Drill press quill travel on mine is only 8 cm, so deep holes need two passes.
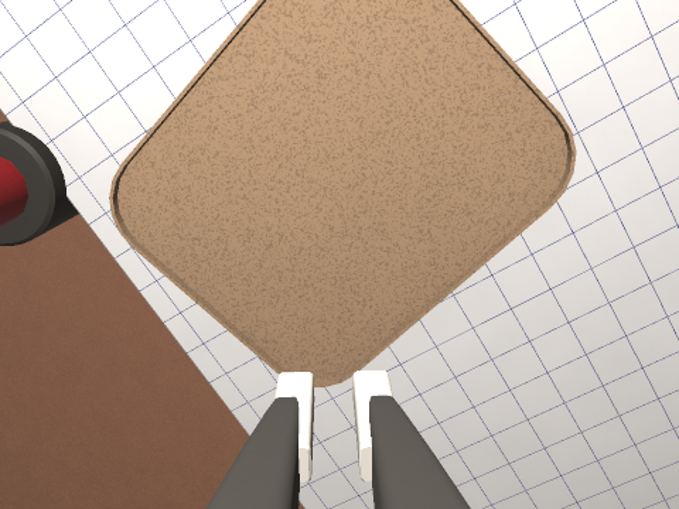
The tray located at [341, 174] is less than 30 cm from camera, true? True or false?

False

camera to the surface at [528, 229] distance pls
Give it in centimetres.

42 cm

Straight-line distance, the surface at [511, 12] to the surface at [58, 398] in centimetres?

149 cm

